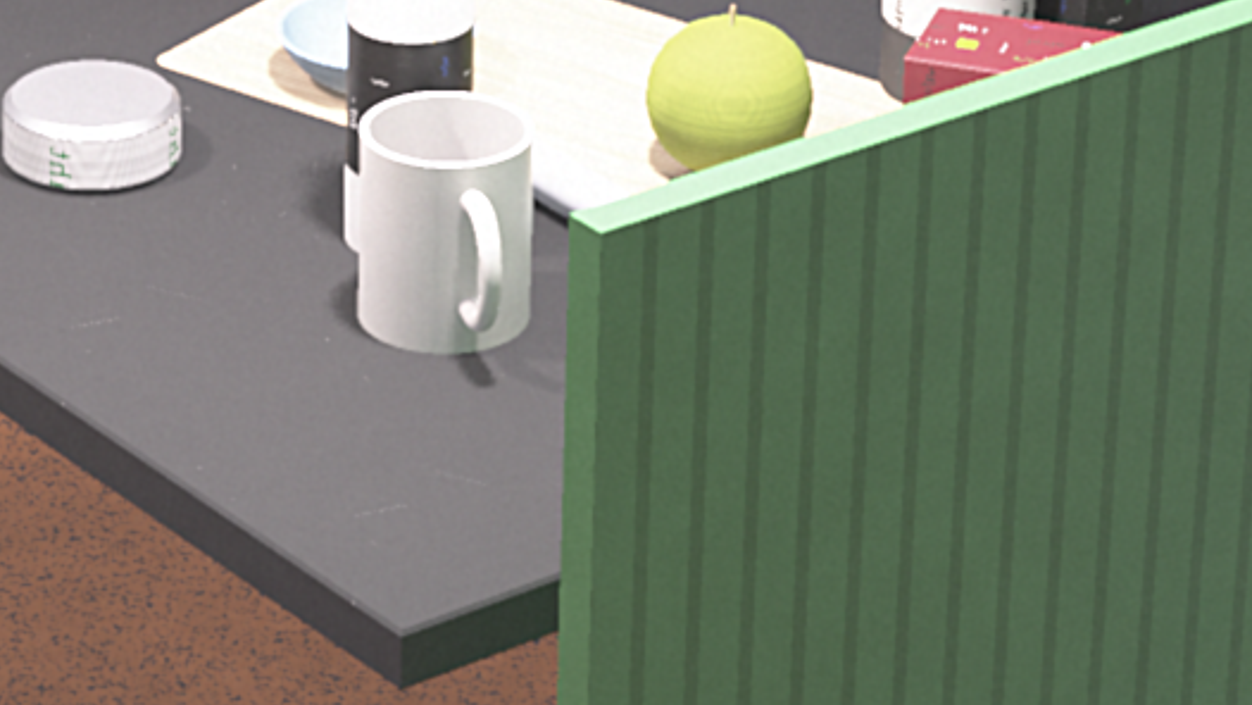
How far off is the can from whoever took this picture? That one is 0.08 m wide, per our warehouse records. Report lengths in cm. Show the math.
True span ≈ 8.0 cm, as given
Opposite edges: (3, 128), (179, 128)
Apparent span = 179 − 3 = 176 px
Focal length ≈ 6290 px
Distance from the camera = focal length × true span / apparent span = 6290 × 8.0 / 176 = 285.9 cm
